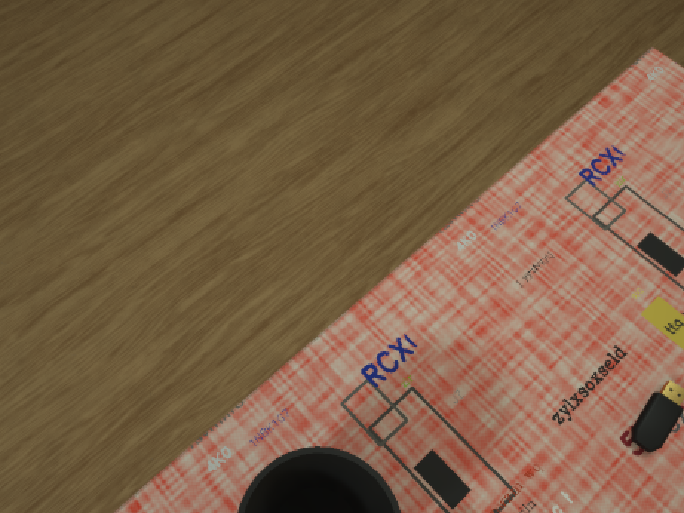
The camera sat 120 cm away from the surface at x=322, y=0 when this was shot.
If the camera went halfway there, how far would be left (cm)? 60 cm.
